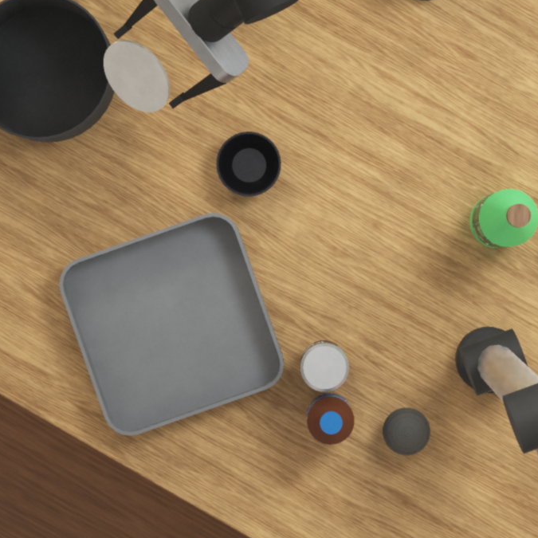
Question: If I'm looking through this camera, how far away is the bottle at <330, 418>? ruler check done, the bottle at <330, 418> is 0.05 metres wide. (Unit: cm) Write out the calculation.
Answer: Actual size ~ 5.0 cm (as stated)
Edges: (307, 418), (353, 418)
Apparent size = 353 - 307 = 46 px
Focal length ~ 2100 px
Depth = focal length * actual size / apparent size = 2100 * 5.0 / 46 = 228.3 cm
